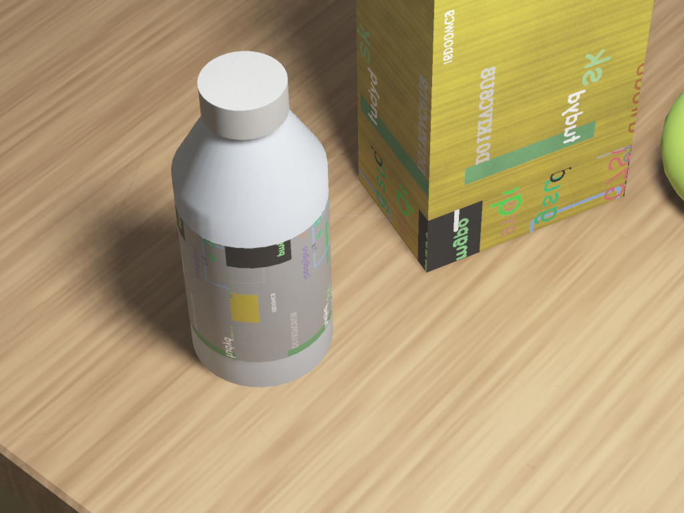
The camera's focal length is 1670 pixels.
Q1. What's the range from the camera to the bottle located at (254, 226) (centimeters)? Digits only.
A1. 56.6

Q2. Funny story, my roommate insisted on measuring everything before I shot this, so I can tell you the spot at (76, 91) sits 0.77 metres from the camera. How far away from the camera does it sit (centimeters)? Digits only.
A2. 77

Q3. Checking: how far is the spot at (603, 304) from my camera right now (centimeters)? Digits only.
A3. 67.6

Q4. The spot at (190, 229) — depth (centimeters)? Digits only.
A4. 59.9

